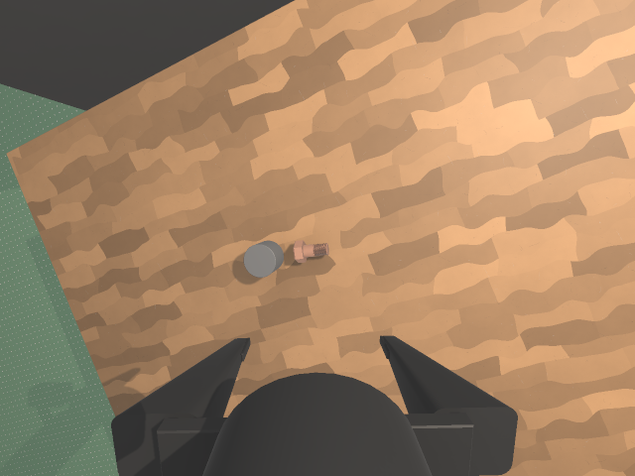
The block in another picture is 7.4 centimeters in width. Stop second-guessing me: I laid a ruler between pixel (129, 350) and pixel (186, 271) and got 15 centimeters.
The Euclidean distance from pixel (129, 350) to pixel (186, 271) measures 15 centimeters.
